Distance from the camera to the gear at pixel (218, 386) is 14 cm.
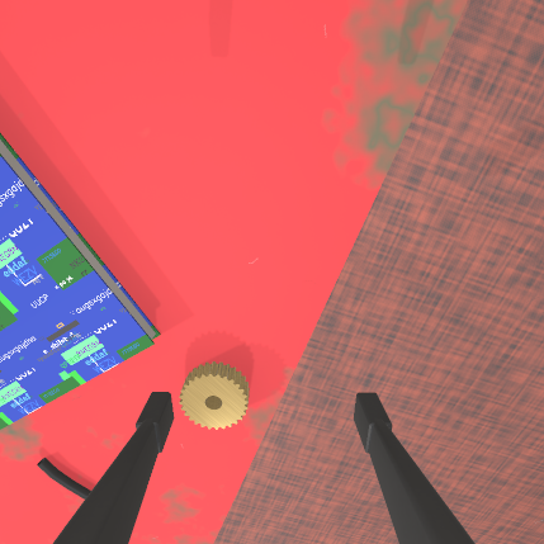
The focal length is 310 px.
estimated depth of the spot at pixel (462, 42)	11 cm
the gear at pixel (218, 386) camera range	14 cm
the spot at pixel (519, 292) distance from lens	14 cm
